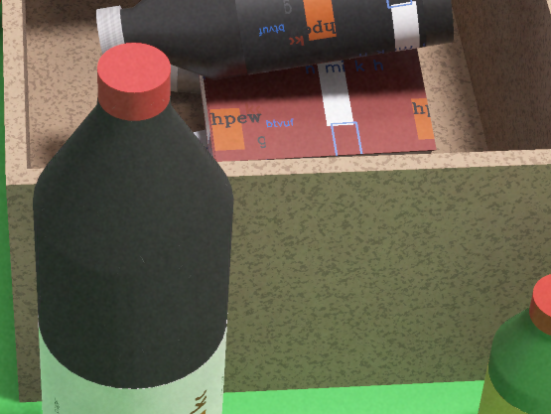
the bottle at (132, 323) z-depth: 88 cm
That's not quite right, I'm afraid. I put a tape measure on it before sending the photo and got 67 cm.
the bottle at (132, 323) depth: 67 cm
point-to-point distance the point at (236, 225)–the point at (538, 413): 13 cm
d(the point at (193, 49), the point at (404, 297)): 13 cm
